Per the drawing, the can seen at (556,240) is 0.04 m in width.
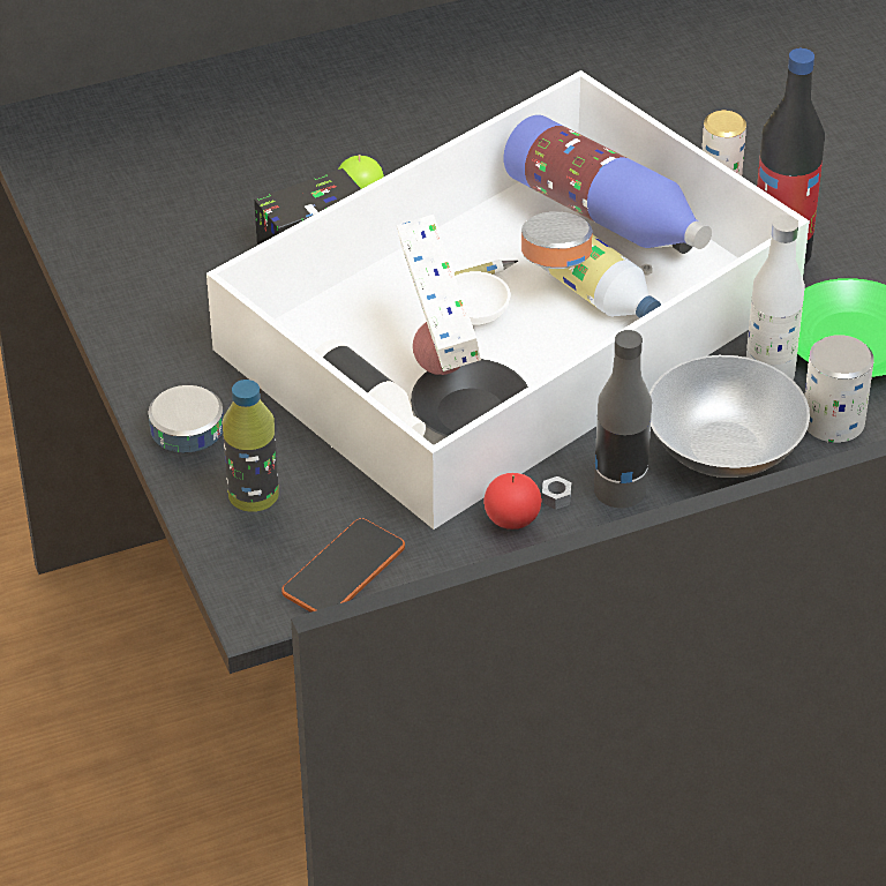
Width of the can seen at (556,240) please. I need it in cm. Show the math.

Physical size ≈ 4.0 cm, as given
No estimate is needed, so the answer is 4.0 cm.
